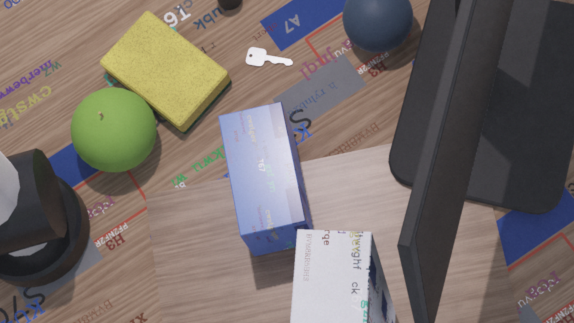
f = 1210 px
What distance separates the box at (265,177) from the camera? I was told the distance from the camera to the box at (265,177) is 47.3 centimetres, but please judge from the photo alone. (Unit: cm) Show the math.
True size ~ 6.6 cm
Endpoints: (231, 186), (301, 172)
Size in the image = sqrt((301 - 231)**2 + (186 - 172)**2) = 71 px
Depth = focal length * true size / size in the image = 1210 * 6.6 / 71 = 112.5 cm
